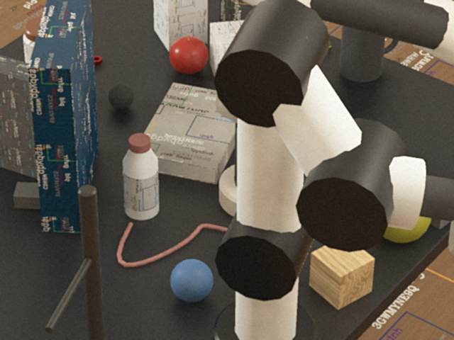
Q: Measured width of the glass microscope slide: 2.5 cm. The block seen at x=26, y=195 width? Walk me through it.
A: Depth ≈ 211.6 cm
Edge pixels: (13, 195), (38, 195)
Apparent span = 38 - 13 = 25 px
Focal length ≈ 1490 px
Real span = depth · apparent span / focal length = 211.6 · 25 / 1490 = 3.6 cm
